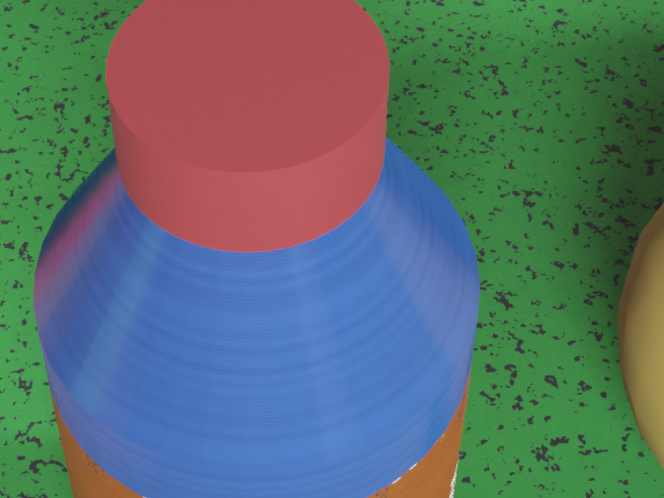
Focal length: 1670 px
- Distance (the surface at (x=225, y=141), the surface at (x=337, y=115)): 1.2 cm
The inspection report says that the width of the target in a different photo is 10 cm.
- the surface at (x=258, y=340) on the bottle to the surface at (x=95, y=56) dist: 17.7 cm
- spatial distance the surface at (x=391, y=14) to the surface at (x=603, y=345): 9.2 cm
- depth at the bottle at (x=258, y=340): 18.3 cm
